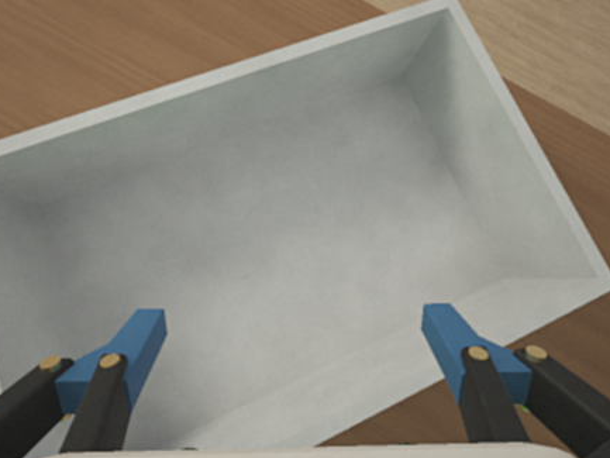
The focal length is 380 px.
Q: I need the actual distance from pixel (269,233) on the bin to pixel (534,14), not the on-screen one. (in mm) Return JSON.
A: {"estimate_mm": 1308}
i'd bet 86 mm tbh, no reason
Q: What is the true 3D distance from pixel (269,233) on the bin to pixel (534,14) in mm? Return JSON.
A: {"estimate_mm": 1308}
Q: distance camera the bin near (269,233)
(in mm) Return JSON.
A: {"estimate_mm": 273}
